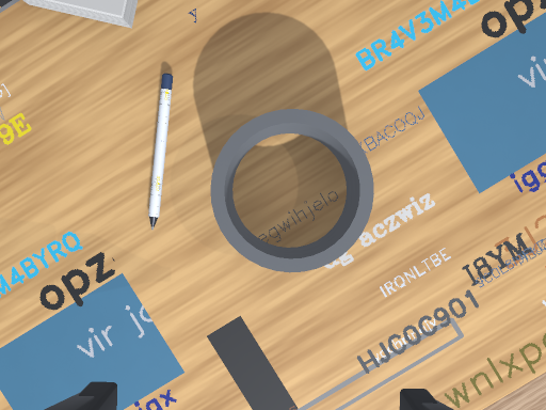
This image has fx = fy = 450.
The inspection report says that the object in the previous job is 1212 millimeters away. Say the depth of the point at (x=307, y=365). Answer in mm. 303 millimeters, roughly.
